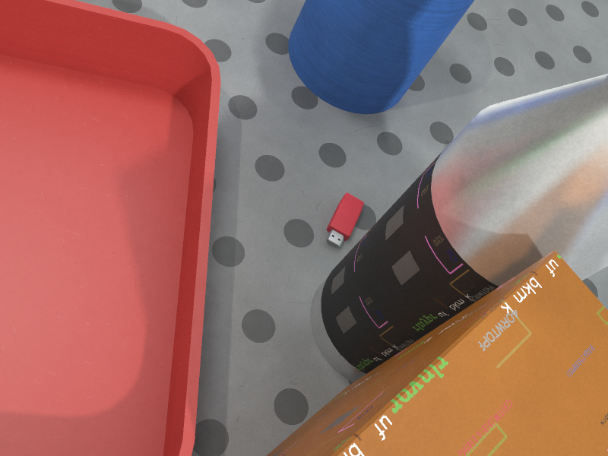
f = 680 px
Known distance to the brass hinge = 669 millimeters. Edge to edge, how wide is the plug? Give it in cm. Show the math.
Distance ≈ 35.4 cm
Opposite edges: (332, 215), (354, 226)
Apparent size = √((354 − 332)² + (226 − 215)²) = 25 px
Physical size = distance × apparent size ÷ focal length = 35.4 × 25 ÷ 680 = 1.3 cm
